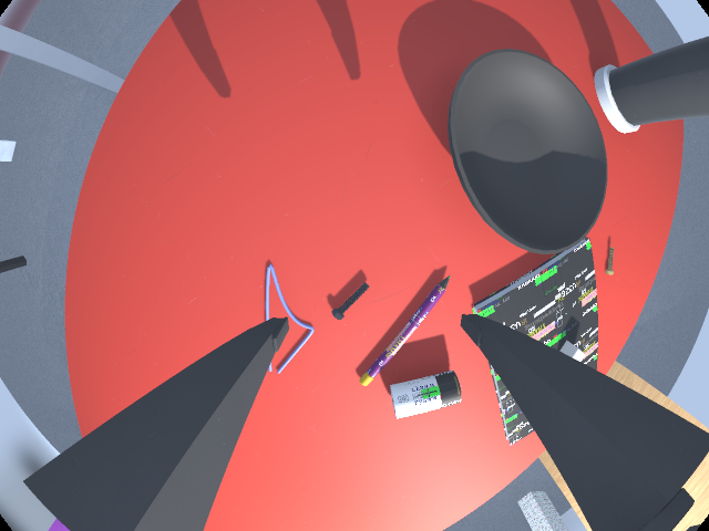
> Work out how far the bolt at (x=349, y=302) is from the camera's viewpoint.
8.4 in.
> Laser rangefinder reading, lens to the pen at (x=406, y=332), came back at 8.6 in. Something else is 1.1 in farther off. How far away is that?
9.7 in.
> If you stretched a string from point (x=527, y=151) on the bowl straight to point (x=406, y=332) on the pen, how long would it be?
7.8 in.
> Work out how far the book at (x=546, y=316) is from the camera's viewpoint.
8.6 in.
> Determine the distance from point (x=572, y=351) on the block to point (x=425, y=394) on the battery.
6.7 in.
